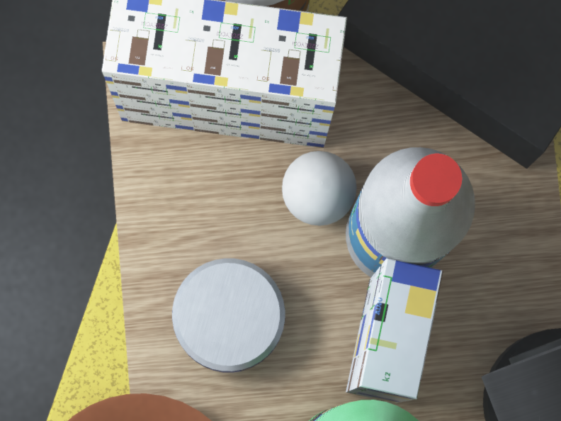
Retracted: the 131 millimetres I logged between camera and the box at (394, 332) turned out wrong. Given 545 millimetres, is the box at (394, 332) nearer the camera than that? No
